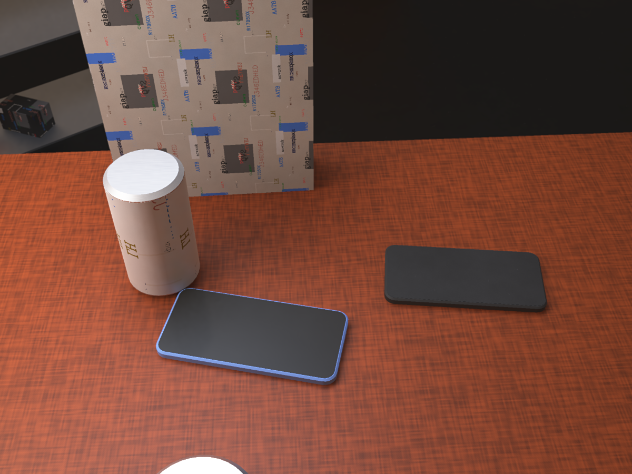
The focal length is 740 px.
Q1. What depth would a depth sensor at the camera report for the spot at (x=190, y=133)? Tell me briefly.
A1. The camera is 707 mm from the spot at (x=190, y=133).

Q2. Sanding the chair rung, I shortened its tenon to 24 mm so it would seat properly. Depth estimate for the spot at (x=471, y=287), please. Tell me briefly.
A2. The camera is 665 mm from the spot at (x=471, y=287).

